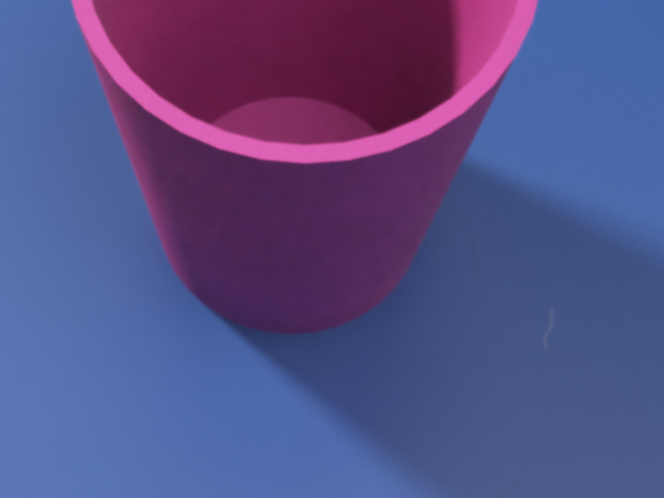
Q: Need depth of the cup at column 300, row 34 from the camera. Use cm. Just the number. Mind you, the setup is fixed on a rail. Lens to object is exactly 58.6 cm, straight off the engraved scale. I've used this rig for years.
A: 58.6
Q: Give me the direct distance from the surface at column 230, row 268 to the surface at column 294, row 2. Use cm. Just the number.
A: 7.8
